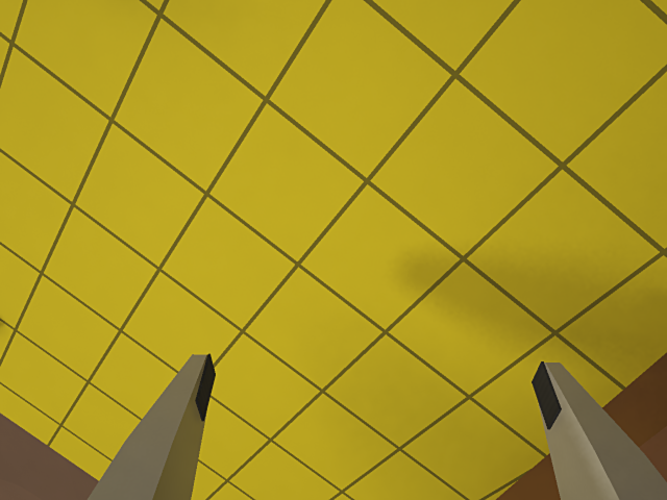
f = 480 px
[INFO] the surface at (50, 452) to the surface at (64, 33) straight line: 22.3 cm.
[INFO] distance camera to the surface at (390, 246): 16.8 cm.
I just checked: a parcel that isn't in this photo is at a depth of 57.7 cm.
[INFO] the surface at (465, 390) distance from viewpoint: 18.6 cm.
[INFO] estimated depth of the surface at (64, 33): 16.2 cm.
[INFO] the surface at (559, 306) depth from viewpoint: 16.3 cm.
